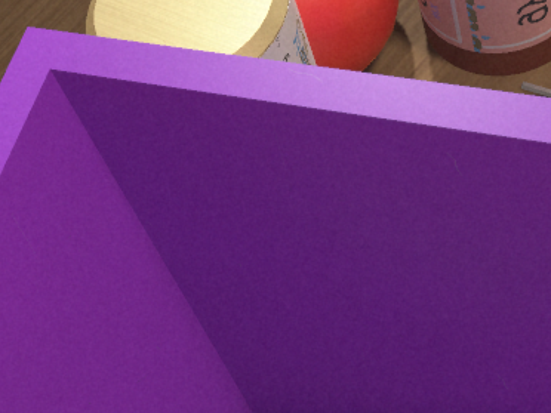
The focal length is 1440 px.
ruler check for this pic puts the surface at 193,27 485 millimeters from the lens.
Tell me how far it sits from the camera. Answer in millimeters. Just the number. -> 485
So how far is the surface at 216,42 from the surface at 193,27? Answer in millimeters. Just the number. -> 12
